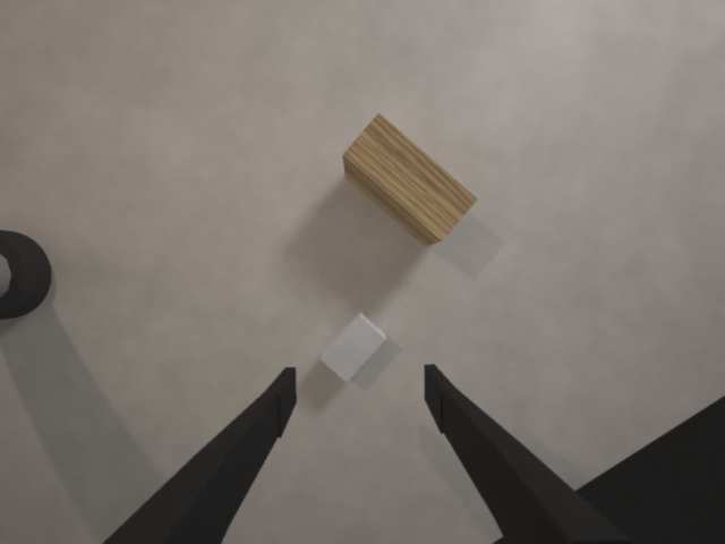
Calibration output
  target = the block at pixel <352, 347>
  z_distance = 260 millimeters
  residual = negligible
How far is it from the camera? 260 millimeters
